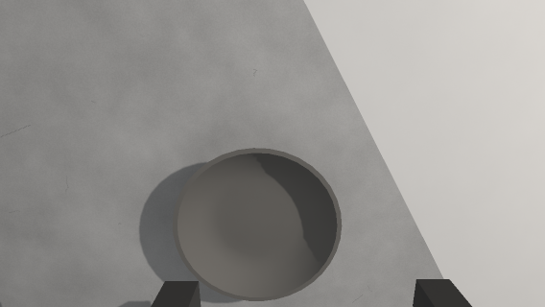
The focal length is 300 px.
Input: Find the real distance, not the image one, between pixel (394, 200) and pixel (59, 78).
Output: about 227 mm
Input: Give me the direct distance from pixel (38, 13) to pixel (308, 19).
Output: about 154 mm
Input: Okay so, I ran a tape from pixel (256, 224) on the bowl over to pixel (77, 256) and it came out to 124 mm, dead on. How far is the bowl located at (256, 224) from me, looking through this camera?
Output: about 199 mm
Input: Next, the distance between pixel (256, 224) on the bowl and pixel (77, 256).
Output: 124 mm
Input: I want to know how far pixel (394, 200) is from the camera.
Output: about 199 mm
